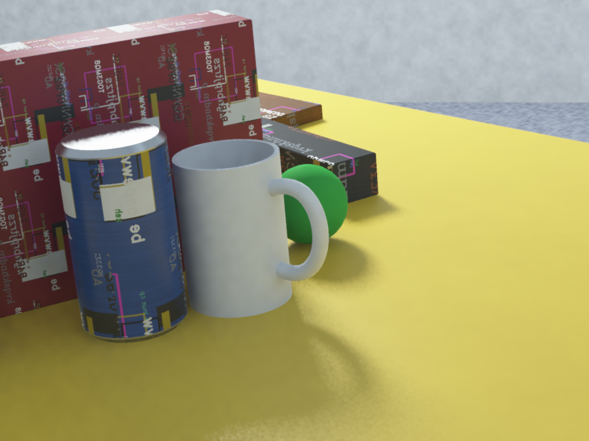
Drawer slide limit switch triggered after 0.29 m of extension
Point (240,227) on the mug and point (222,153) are 0.07 m apart.
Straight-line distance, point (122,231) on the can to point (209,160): 0.1 m.
